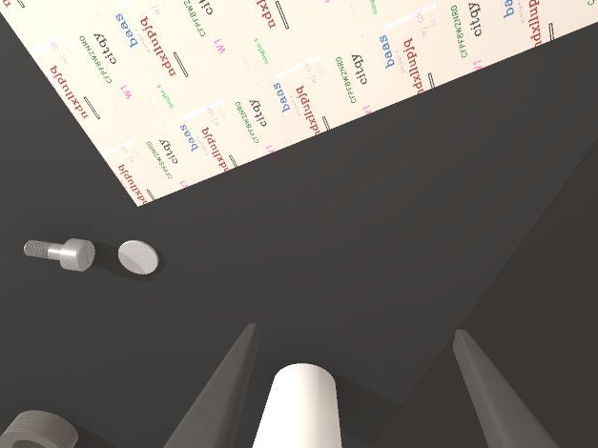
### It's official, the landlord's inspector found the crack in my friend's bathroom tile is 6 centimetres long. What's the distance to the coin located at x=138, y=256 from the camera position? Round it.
24 centimetres

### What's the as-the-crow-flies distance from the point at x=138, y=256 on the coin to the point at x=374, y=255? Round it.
15 centimetres

